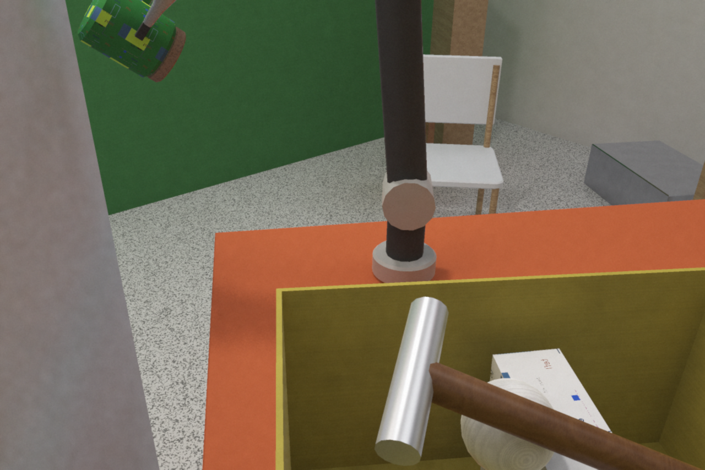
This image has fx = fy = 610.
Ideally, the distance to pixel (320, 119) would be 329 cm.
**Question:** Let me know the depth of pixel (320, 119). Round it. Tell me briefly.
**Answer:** 376 cm or so.

